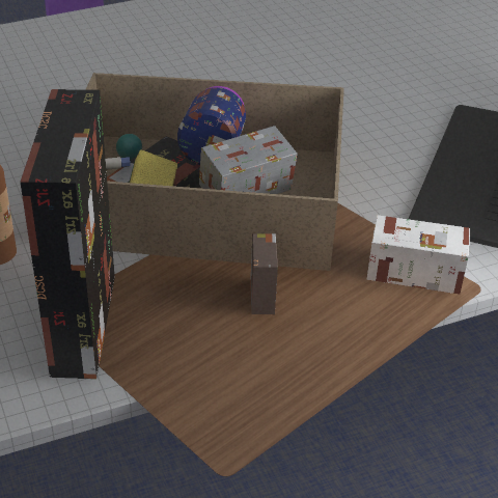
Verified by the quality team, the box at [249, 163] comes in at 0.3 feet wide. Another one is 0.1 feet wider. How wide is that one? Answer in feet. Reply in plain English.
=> That would be 0.4 feet.
